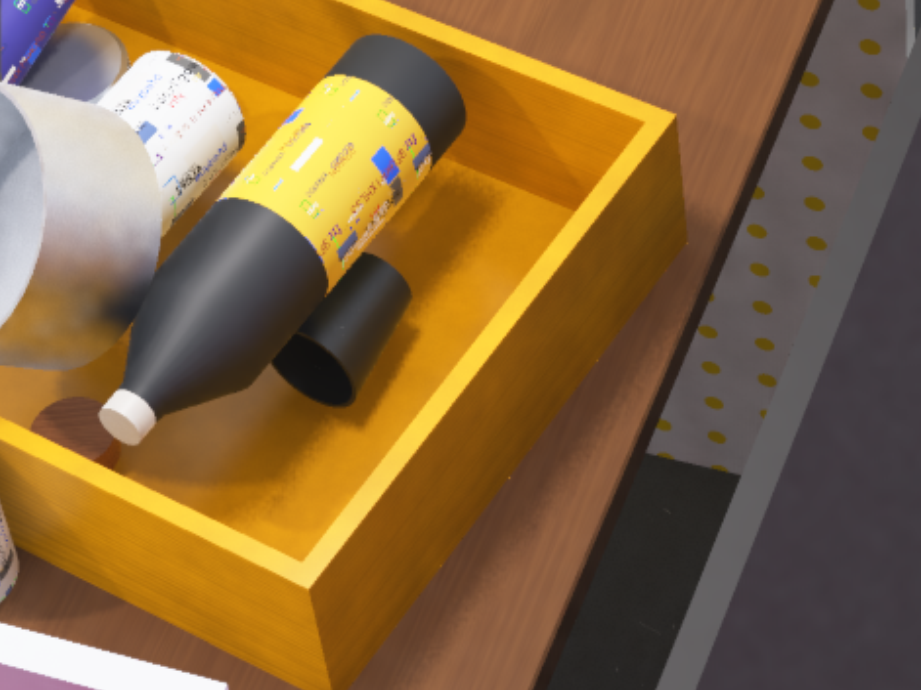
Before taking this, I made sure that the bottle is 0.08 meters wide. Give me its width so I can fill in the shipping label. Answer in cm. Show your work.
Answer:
True size = 8.0 cm (your figure)
So the width is 8.0 cm.
